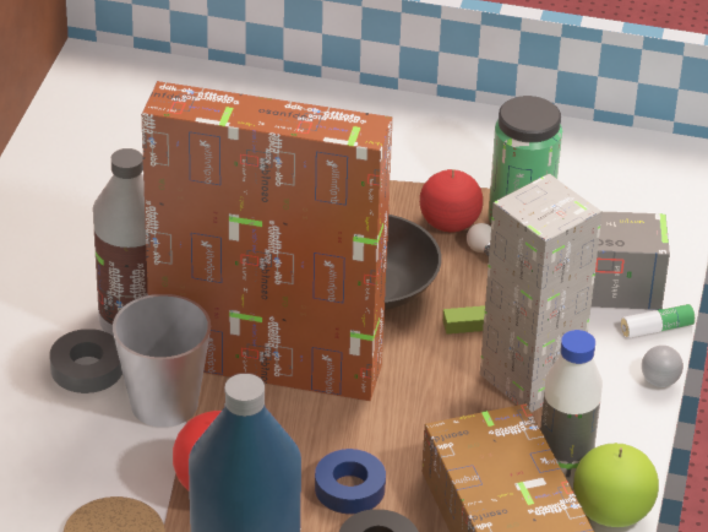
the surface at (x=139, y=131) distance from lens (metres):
2.61
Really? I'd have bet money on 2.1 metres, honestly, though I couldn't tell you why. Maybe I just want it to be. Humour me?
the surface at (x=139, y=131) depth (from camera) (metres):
2.61
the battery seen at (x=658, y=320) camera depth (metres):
2.37
